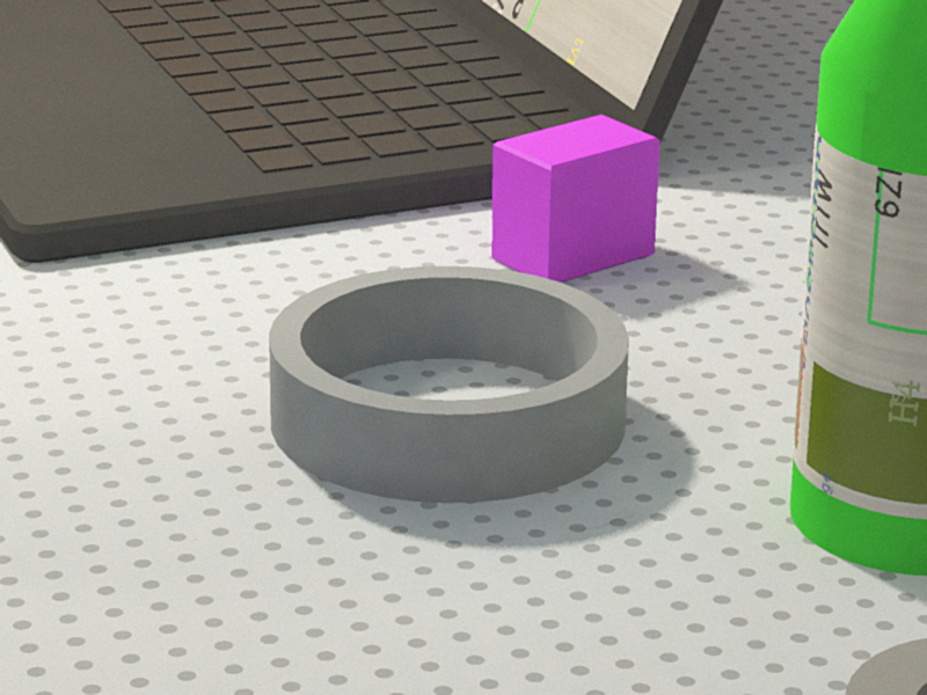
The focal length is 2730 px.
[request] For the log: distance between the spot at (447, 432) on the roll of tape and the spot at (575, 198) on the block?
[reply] About 143 mm.
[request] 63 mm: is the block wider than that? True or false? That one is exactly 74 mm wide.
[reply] true
